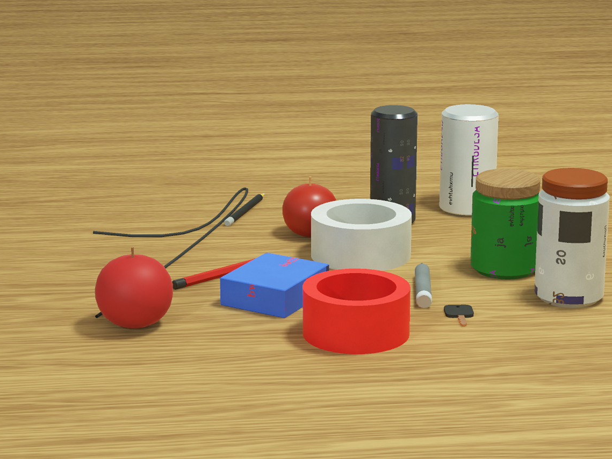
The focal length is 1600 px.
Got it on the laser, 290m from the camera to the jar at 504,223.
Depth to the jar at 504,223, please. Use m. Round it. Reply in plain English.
It looks closer to 1.6m, so I'd double-check that 290m.
